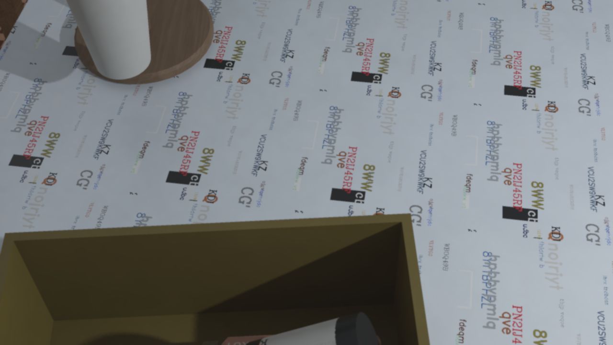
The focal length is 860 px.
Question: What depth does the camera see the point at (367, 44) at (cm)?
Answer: Roughly 93.2 cm

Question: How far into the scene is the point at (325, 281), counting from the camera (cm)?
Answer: Roughly 69.2 cm

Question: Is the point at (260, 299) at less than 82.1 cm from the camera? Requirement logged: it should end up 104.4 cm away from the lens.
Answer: Yep

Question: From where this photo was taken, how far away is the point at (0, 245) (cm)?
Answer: Roughly 77.6 cm

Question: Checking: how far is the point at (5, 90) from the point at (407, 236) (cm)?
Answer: Roughly 49.5 cm

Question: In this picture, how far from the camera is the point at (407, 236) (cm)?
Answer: Roughly 62.5 cm

